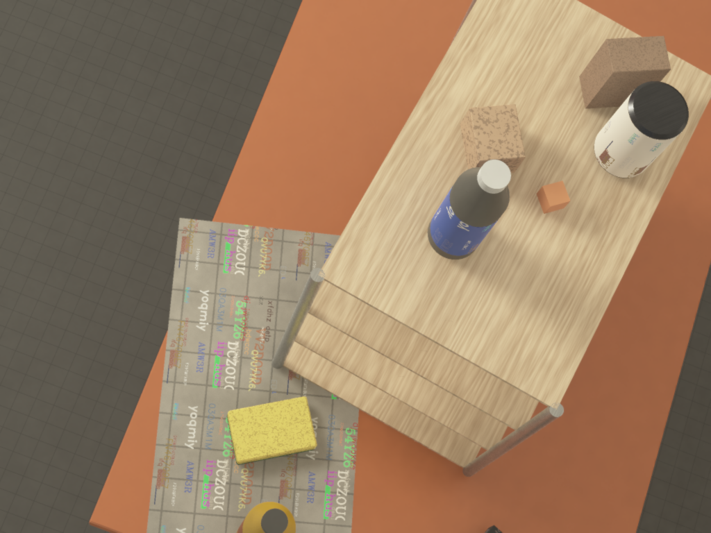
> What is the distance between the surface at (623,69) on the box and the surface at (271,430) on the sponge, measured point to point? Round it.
Approximately 0.7 meters
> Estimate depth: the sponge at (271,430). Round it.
Approximately 1.8 meters
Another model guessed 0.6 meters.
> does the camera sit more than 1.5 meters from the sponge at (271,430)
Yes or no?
Yes
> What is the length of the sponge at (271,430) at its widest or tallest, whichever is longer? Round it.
Approximately 0.1 meters
